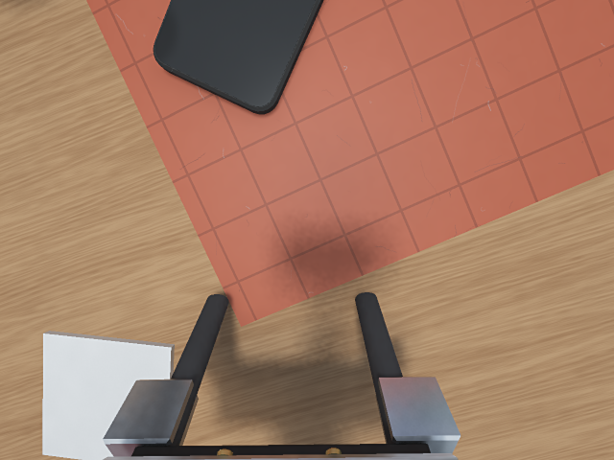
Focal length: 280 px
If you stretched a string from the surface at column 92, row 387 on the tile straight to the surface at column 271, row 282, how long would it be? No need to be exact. ~13 cm
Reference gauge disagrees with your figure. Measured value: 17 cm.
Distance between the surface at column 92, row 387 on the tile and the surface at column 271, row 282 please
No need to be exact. 17 cm
